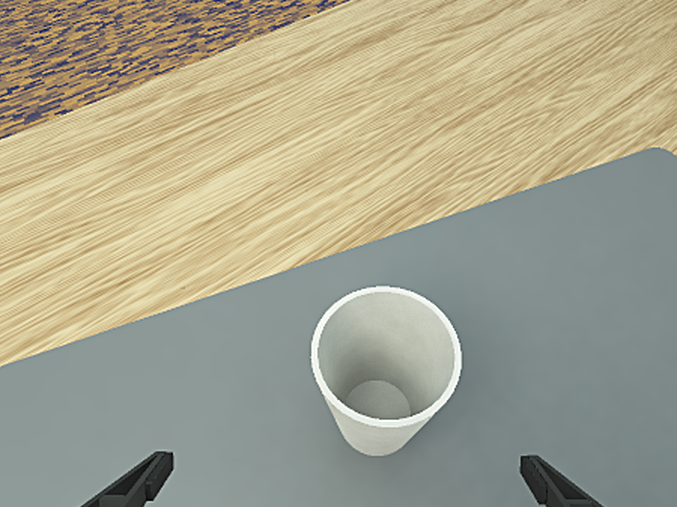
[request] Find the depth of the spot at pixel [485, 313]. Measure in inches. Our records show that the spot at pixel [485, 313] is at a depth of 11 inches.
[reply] 11 inches.
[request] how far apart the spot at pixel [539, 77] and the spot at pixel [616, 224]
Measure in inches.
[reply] 6.9 inches.
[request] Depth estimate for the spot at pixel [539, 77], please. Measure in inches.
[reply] 16.6 inches.
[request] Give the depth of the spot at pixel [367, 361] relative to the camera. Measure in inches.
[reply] 9.3 inches.
